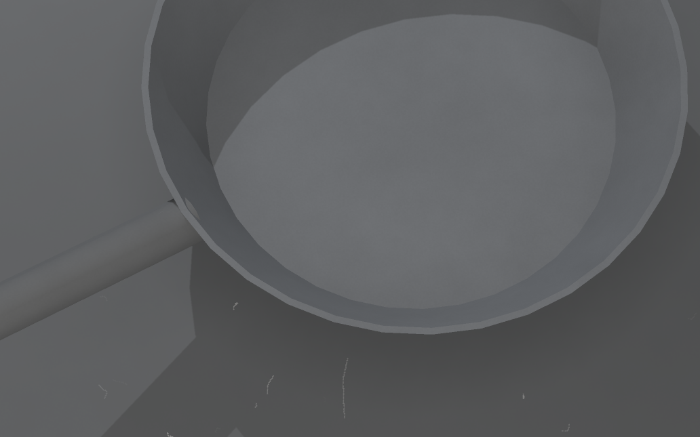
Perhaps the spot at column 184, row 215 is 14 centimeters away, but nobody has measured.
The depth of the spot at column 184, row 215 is 108.8 centimeters.
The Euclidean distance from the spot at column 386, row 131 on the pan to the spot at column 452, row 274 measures 7.5 centimeters.
